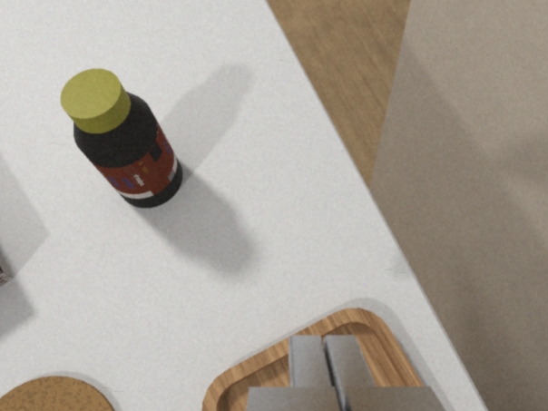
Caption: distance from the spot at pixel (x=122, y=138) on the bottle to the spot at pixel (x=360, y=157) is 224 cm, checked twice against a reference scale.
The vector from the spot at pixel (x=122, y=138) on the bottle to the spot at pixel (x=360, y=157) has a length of 224 cm.
